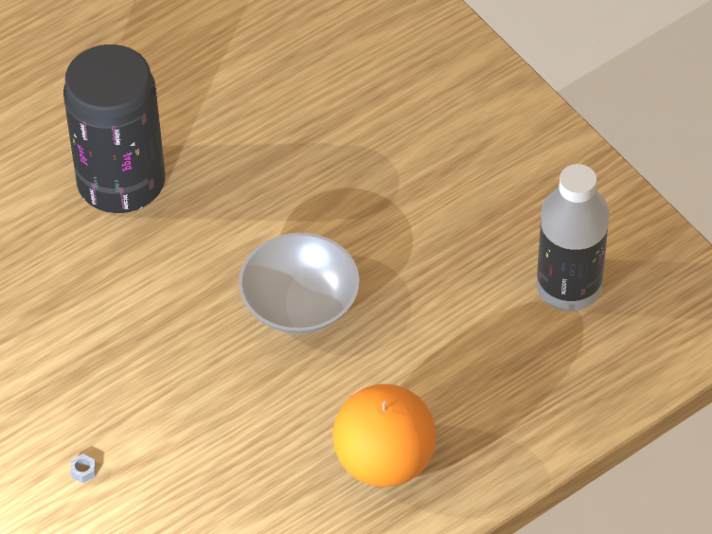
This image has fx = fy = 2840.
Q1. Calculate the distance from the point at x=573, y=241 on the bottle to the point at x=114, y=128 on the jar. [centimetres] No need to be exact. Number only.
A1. 40

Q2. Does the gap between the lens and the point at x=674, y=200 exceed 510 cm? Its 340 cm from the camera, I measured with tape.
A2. No.

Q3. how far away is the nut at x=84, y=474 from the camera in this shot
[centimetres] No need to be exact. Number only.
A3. 240

